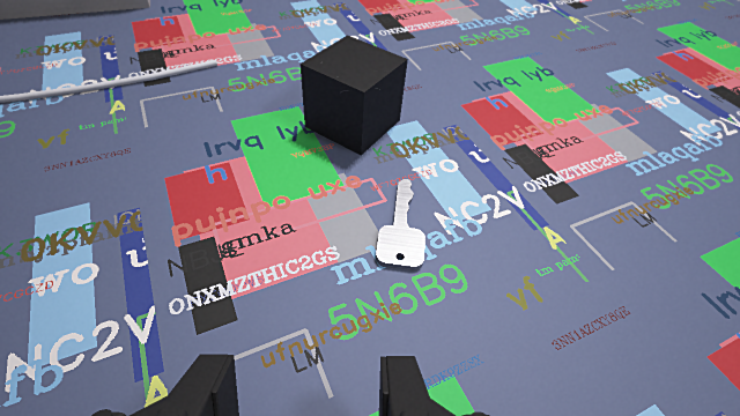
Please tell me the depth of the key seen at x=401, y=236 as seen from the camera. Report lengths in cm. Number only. 20
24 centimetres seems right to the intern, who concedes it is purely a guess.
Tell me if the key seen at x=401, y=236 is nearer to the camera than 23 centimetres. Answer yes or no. Yes
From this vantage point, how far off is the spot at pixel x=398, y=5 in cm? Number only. 37
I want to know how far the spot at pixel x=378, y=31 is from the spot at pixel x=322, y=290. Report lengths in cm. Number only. 23
